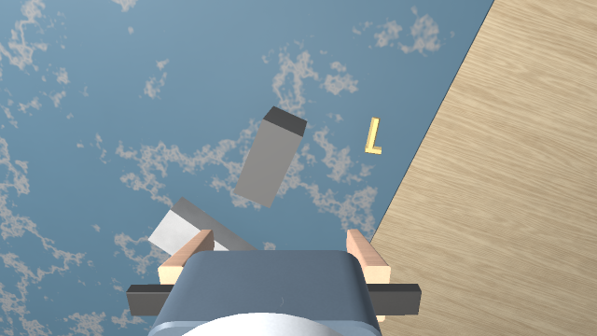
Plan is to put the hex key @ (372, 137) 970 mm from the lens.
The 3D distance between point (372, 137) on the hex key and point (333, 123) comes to 48 mm.
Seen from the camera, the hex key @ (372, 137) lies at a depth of 361 mm.
